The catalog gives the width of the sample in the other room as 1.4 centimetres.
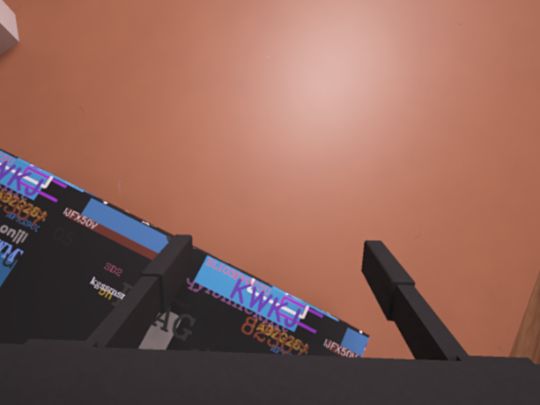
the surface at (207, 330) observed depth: 16 centimetres
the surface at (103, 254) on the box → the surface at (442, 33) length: 29 centimetres
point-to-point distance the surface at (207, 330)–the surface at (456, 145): 22 centimetres
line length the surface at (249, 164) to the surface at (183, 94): 7 centimetres
